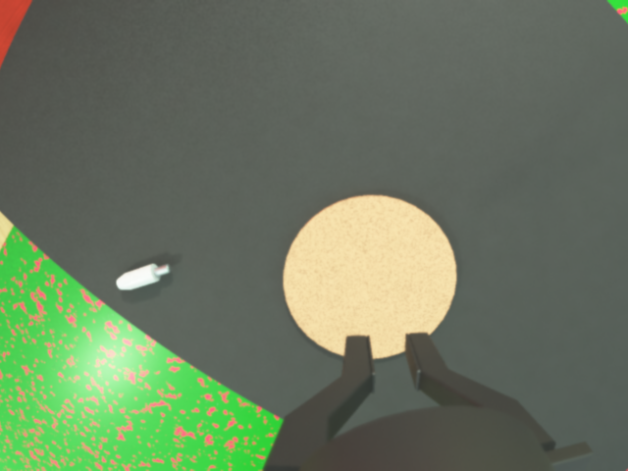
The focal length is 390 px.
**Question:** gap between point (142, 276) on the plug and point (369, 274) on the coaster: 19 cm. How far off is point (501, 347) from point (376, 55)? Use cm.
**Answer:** around 27.7 cm

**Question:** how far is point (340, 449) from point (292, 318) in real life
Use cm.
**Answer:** around 22.7 cm

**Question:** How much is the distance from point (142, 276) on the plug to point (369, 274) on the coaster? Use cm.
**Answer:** 19 cm

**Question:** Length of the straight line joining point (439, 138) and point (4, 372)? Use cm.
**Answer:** around 57.5 cm

